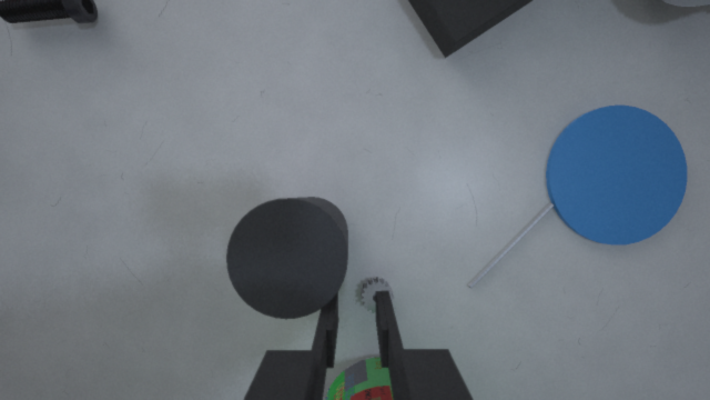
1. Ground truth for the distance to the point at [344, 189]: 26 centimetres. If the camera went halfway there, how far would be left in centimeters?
13
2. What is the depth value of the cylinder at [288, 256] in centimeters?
15.5
